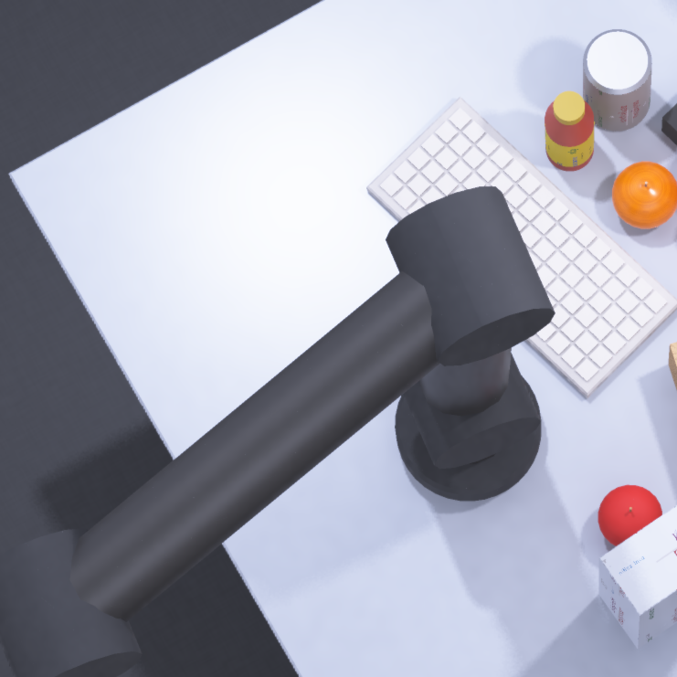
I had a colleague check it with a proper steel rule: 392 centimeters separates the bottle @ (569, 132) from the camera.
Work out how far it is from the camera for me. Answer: 392 centimeters
